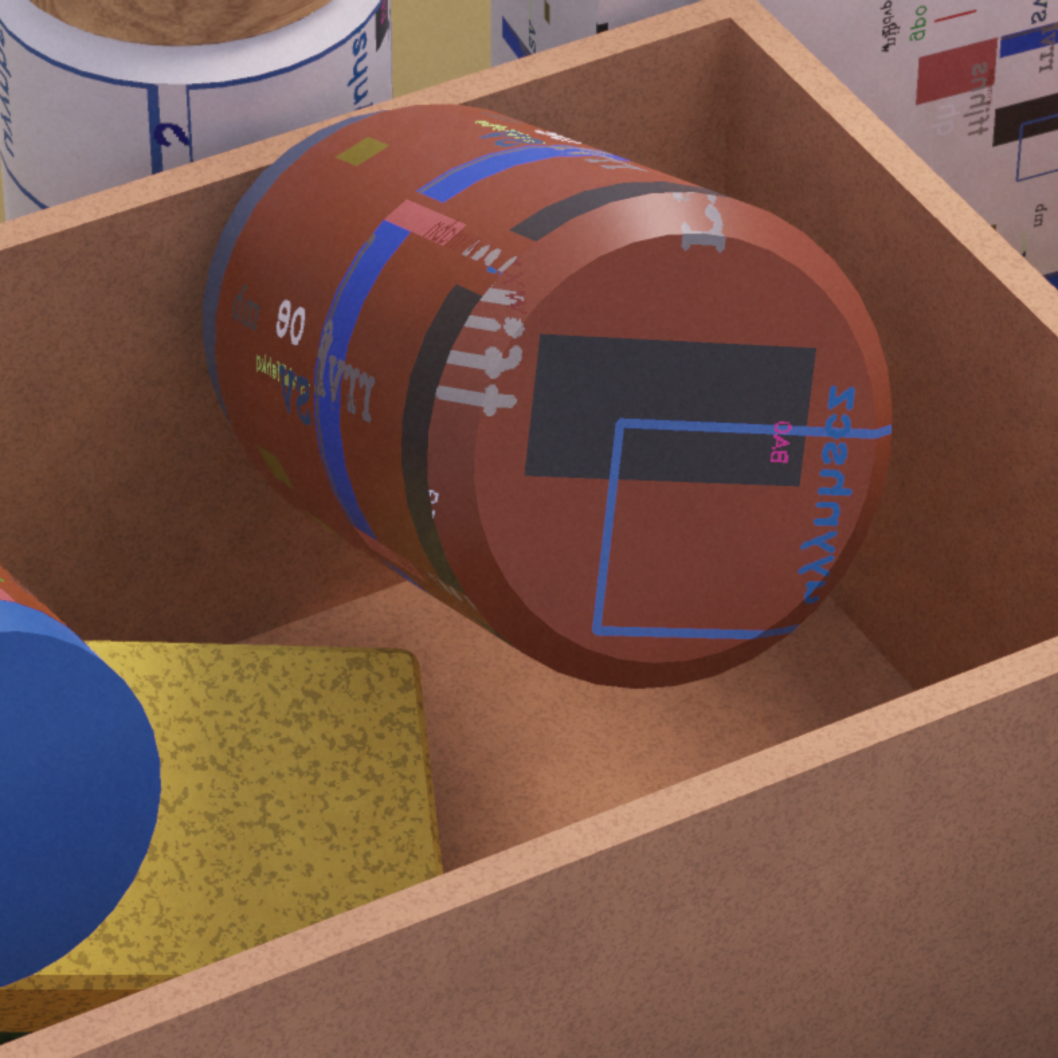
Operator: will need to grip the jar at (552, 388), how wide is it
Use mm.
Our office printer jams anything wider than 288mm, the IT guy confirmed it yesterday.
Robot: 84mm
